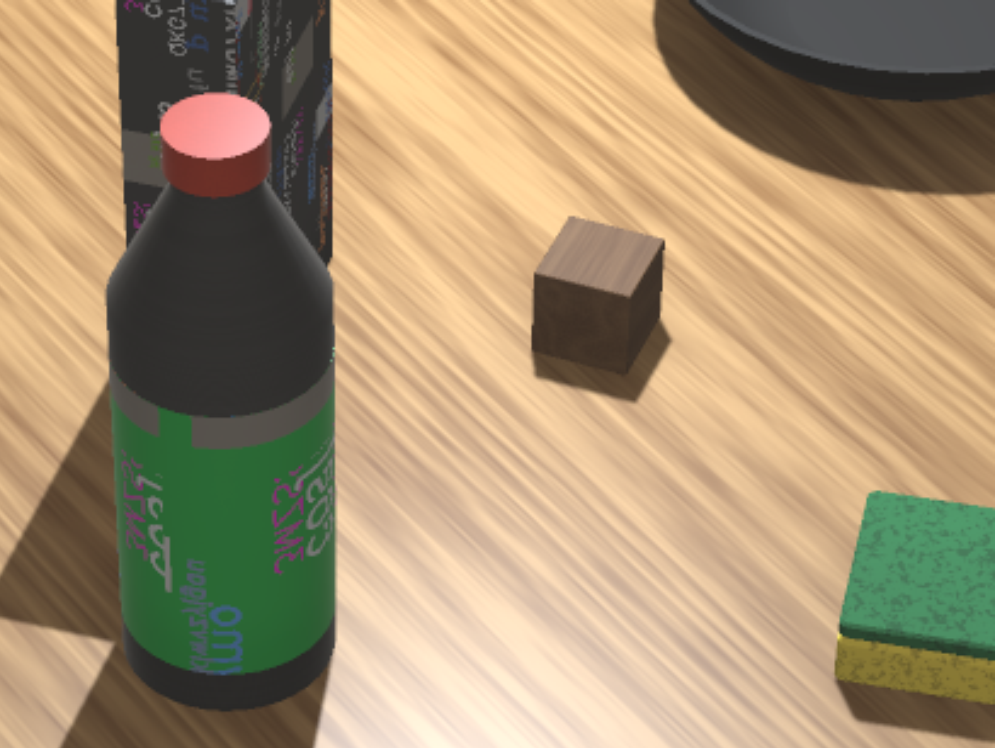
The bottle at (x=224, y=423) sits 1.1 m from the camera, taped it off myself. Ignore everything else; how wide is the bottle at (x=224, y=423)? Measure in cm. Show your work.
Distance ≈ 110.0 cm (given)
Opposite edges: (113, 402), (334, 401)
Span in the image = √((334 − 113)² + (402 − 401)²) = 221 px
Focal length ≈ 4340 px
True span = distance × span in the image ÷ focal length = 110.0 × 221 ÷ 4340 = 5.6 cm
